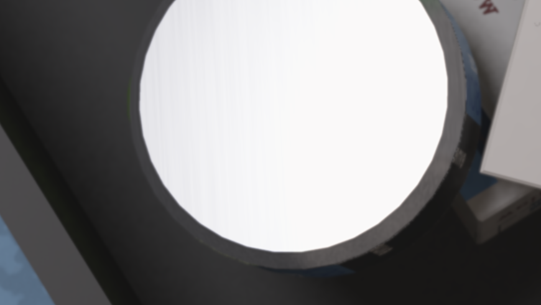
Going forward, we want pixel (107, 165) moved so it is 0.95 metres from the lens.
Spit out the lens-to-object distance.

Around 0.734 metres

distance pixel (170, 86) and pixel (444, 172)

Around 0.072 metres

